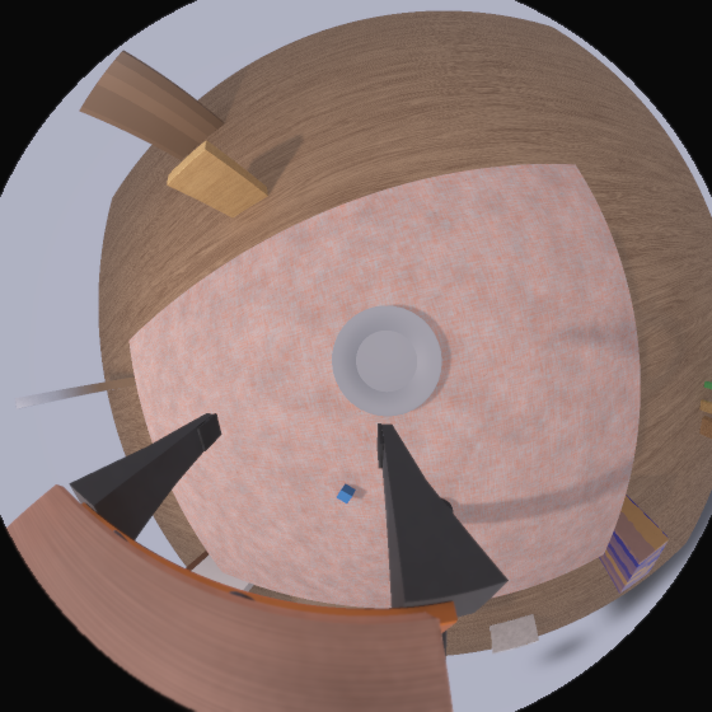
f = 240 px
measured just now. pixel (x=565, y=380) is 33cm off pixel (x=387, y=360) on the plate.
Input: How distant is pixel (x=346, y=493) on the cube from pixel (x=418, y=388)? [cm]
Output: 24.5 cm
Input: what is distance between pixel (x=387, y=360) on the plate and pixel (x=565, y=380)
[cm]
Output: 33 cm
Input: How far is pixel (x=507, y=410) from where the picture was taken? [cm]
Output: 34.9 cm
